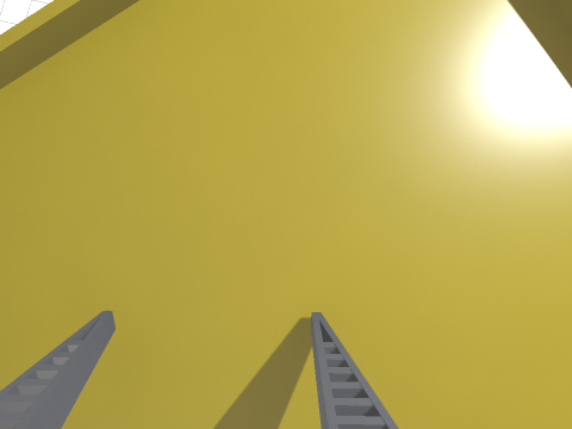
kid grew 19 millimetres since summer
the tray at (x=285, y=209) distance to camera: 124 millimetres
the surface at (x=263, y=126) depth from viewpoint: 126 millimetres
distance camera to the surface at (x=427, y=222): 122 millimetres
